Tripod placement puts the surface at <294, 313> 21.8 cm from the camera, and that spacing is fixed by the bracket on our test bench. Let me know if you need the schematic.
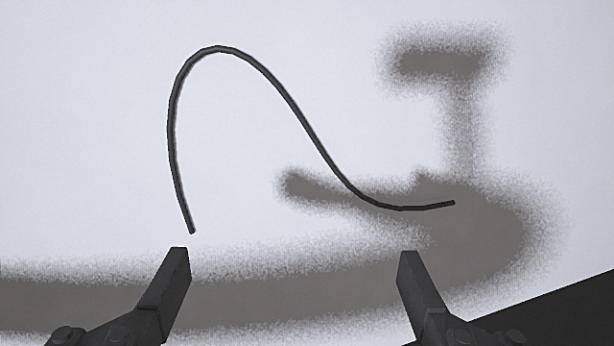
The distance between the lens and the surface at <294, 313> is 21.8 cm.
